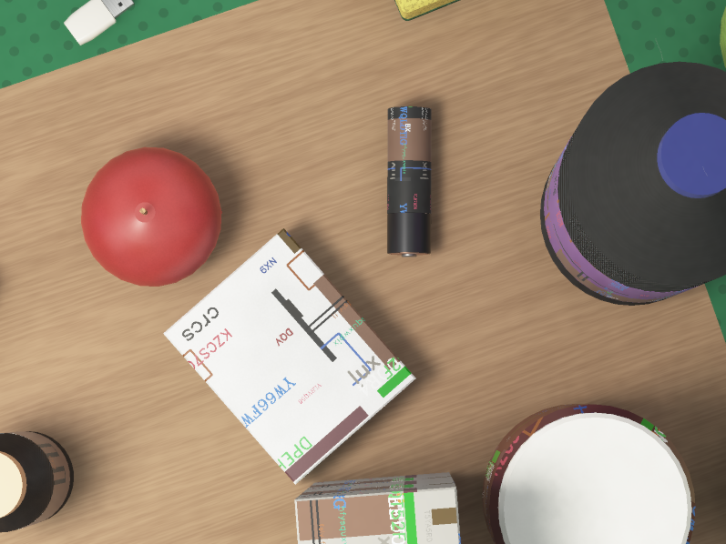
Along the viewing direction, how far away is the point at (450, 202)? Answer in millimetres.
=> 1256 mm
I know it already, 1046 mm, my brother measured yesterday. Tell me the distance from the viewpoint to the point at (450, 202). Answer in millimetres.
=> 1046 mm
